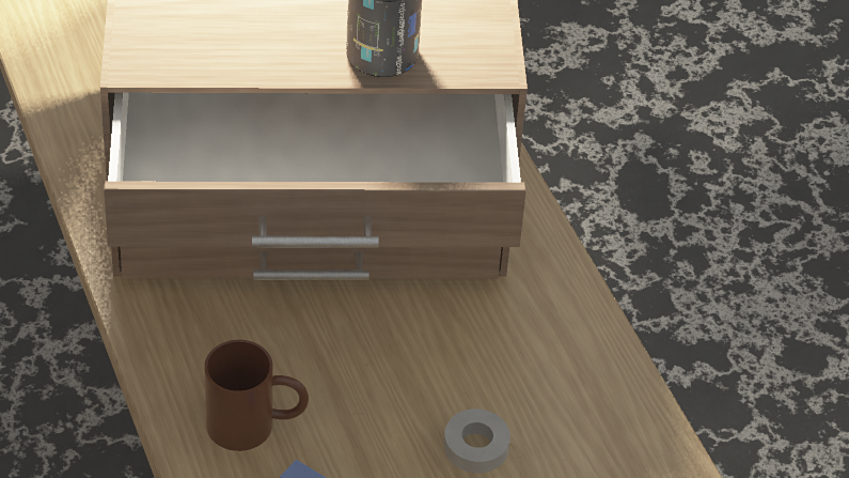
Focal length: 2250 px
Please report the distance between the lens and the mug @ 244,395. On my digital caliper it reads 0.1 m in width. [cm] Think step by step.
Actual span = 10.0 cm (your figure)
Edges: (207, 431), (273, 365)
Span in pixels = √((273 - 207)² + (431 - 365)²) = 93 px
Distance from the camera = focal length · actual span / span in pixels = 2250 · 10.0 / 93 = 241.9 cm
